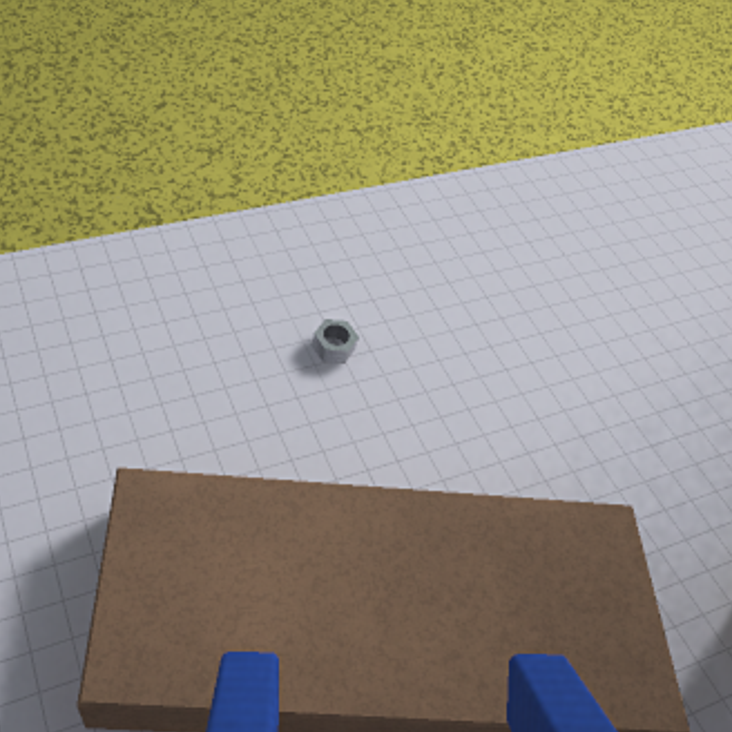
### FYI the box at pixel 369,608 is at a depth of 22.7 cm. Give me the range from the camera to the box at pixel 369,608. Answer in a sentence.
The z-distance from the camera to the box at pixel 369,608 is 22.7 cm.

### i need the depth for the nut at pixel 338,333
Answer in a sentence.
The range from the camera to the nut at pixel 338,333 is 31.8 cm.

